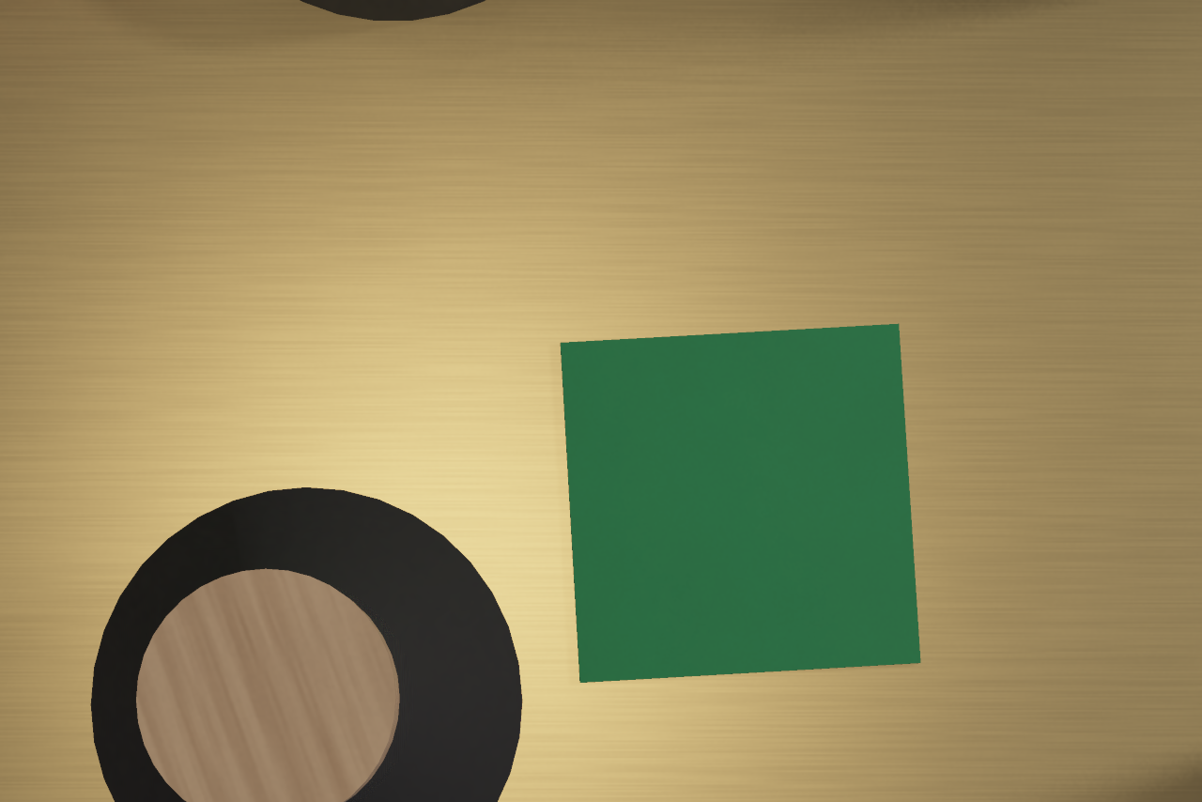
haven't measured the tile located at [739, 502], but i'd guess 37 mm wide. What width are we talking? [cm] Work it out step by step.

Distance ≈ 69.0 cm
Opposite edges: (570, 512), (909, 493)
Size in the image = √((909 − 570)² + (512 − 493)²) = 340 px
Focal length ≈ 3950 px
Physical size = distance × size in the image ÷ focal length = 69.0 × 340 ÷ 3950 = 5.9 cm
